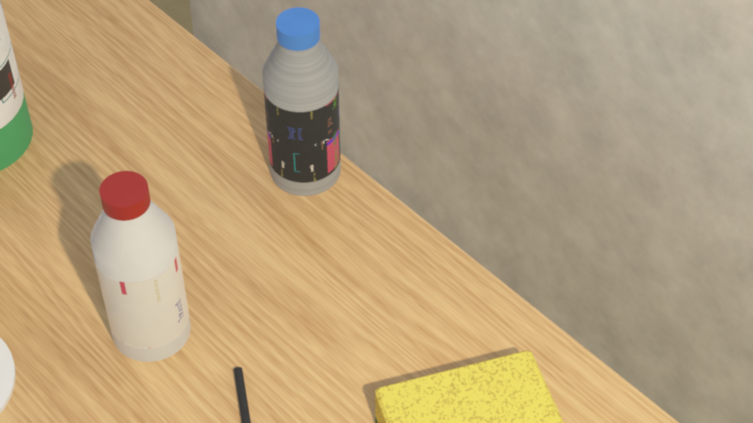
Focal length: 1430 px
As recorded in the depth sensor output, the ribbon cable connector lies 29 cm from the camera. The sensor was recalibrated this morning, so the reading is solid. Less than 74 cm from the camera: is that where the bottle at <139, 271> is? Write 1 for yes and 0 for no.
0

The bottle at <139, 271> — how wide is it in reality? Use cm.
roughly 5 cm

